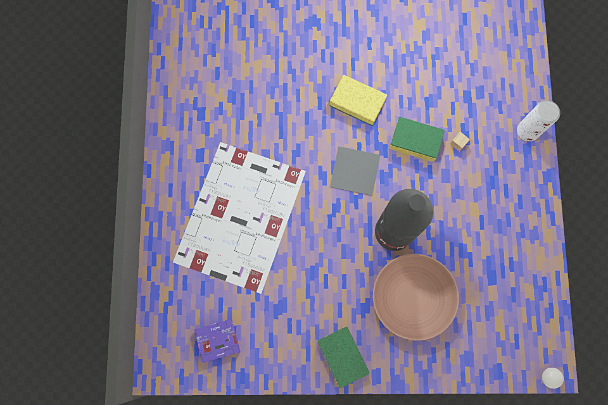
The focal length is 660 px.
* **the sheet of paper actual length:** 30 centimeters.
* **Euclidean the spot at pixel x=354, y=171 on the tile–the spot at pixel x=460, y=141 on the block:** 25 centimeters.
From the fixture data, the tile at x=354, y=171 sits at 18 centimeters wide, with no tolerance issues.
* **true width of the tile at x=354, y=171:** 18 centimeters.
